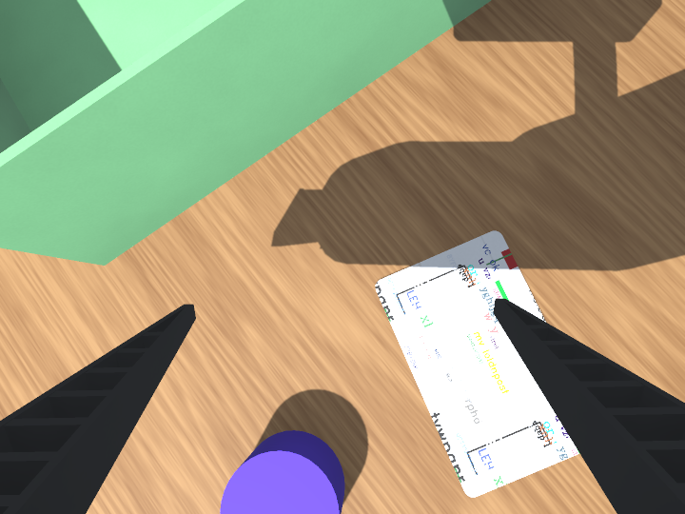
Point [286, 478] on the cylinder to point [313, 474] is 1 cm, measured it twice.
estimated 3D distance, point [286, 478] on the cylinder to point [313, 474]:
1 cm
